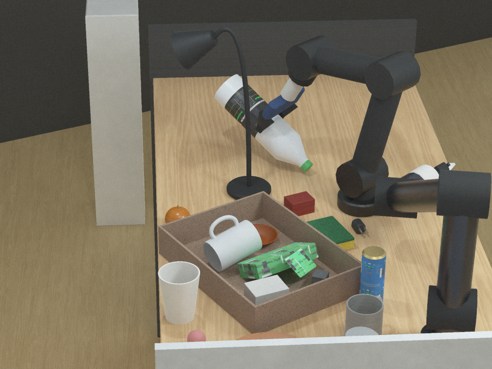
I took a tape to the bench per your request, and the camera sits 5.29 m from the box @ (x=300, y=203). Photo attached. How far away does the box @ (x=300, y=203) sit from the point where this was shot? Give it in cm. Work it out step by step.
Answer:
Distance ~ 529.0 cm (from the question)
So the depth is 529.0 cm.
